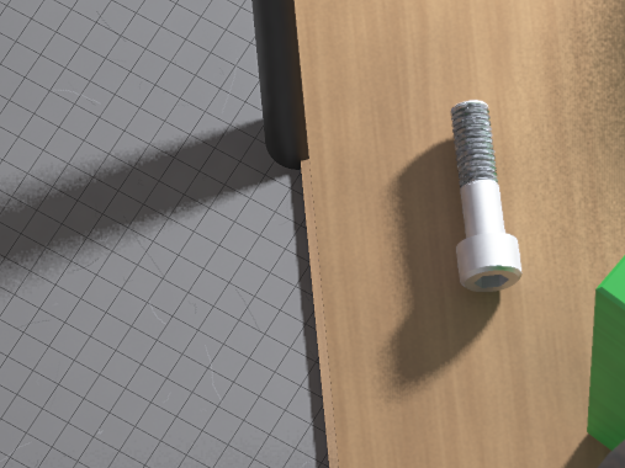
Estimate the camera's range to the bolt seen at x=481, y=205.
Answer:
95.6 cm
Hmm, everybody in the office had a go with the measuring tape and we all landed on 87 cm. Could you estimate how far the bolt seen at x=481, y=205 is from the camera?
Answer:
87 cm
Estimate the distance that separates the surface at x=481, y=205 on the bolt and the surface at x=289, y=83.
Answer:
28 cm
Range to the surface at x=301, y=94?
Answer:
115.2 cm
